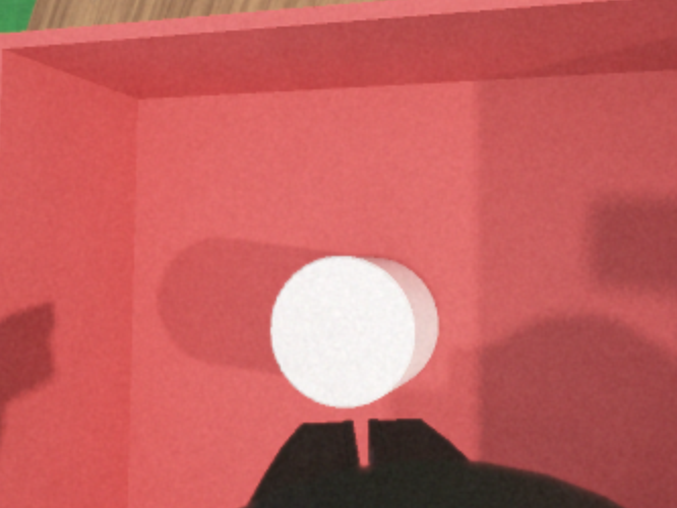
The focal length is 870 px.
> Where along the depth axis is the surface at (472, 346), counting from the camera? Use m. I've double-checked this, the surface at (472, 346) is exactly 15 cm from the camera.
0.15
